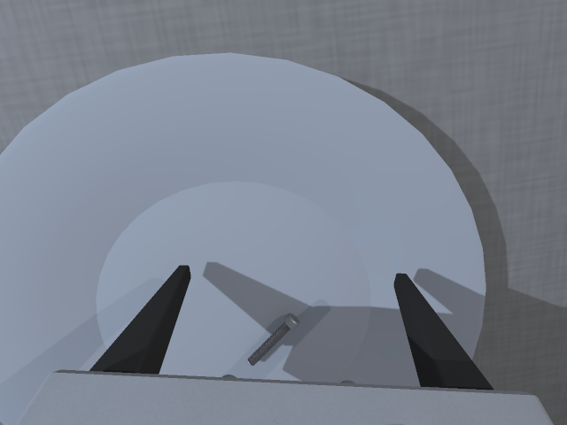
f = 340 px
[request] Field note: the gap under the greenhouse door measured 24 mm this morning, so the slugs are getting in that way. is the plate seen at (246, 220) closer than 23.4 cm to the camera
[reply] Yes
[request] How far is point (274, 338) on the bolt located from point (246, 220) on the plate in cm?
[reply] Roughly 6.4 cm
